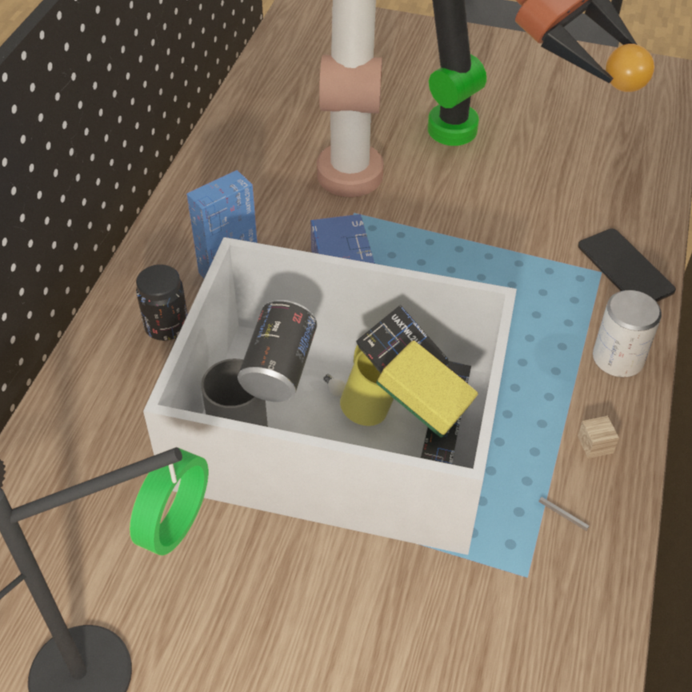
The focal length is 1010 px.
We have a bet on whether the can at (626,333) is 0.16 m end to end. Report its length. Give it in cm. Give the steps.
Distance from the camera: about 140.5 cm
Edge pixels: (612, 374), (640, 292)
Size in pixels = sqrt((640 - 612)^2 + (374 - 292)^2) = 87 px
Physical size = distance from the camera * size in pixels / focal length = 140.5 * 87 / 1010 = 12.1 cm
